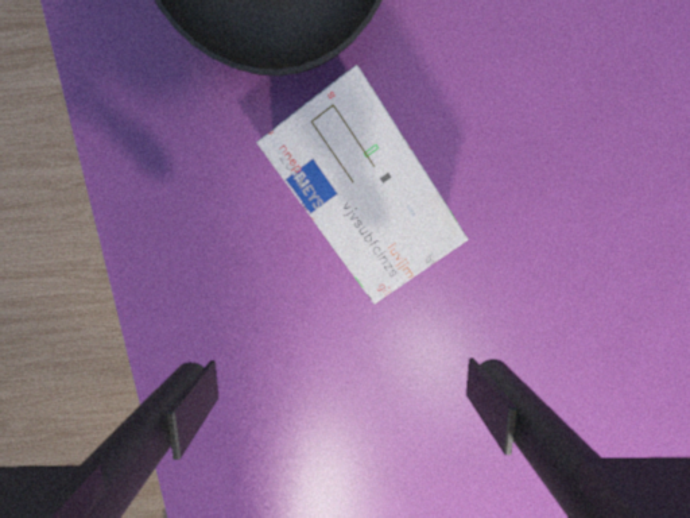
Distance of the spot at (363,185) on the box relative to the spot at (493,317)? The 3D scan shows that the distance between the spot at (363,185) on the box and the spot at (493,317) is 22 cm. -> 22 cm
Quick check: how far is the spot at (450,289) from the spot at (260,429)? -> approx. 27.9 cm
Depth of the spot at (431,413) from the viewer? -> approx. 35.1 cm
